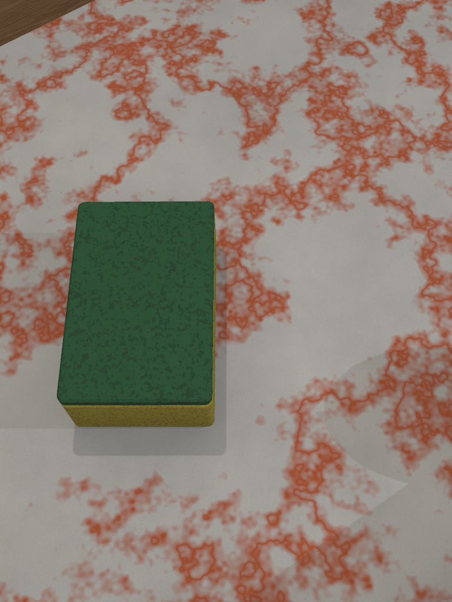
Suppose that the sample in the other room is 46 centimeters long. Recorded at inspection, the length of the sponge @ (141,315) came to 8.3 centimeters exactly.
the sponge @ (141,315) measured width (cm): 5.2
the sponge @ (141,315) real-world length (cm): 8.3
